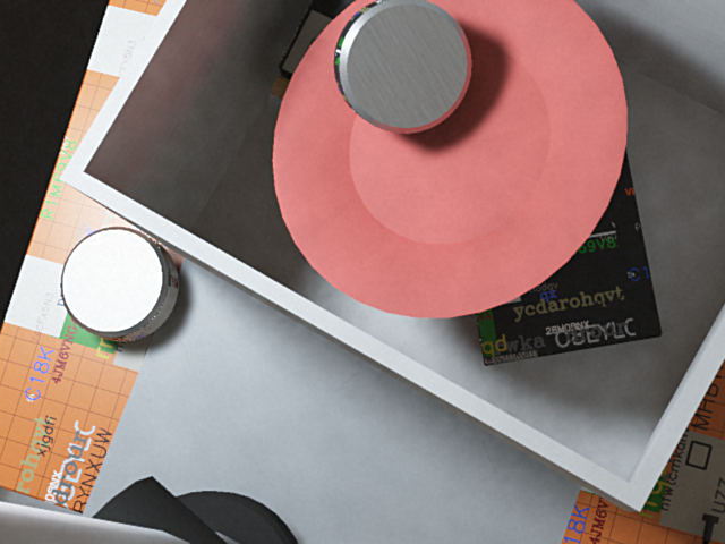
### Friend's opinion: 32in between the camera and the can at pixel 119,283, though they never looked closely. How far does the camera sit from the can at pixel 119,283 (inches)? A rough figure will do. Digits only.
40

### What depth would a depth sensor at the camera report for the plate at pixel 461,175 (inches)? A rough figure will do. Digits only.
34

